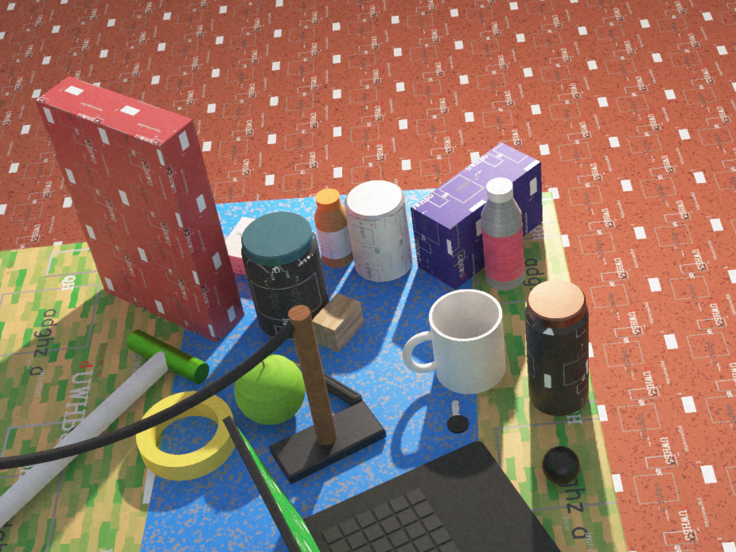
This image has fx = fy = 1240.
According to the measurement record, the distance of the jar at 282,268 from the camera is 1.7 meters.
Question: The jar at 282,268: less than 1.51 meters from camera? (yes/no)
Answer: No.

